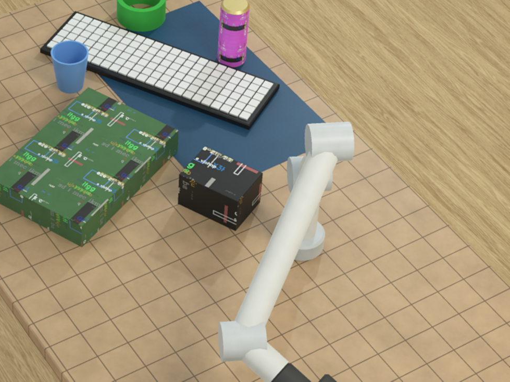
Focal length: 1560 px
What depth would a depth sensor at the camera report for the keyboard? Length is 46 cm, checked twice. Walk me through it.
Physical size ~ 46.0 cm (given)
Opposite edges: (55, 32), (265, 107)
Size in the image = sqrt((265 - 55)**2 + (107 - 32)**2) = 223 px
Depth = focal length * physical size / size in the image = 1560 * 46.0 / 223 = 321.8 cm
